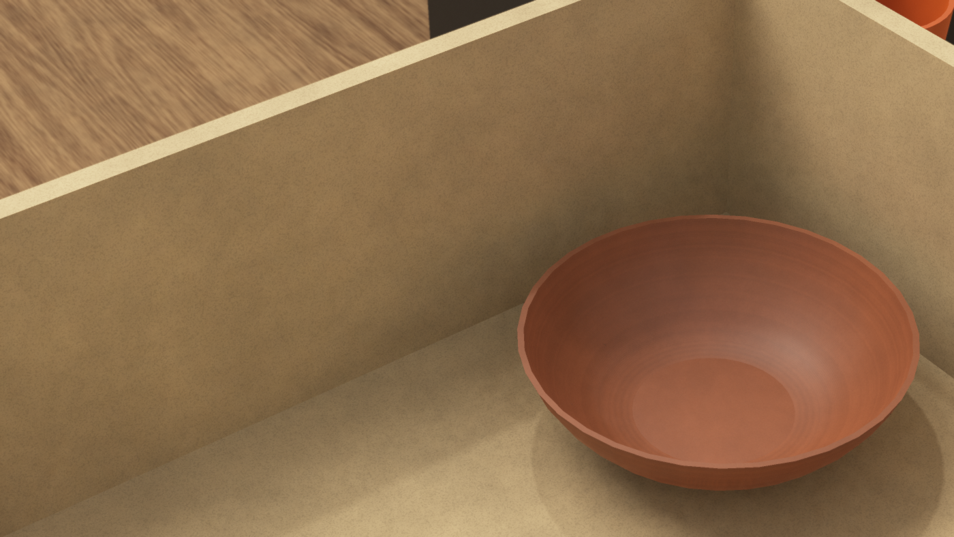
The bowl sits 98.1 cm from the camera.
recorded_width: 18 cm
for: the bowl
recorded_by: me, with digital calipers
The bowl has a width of 18 cm.
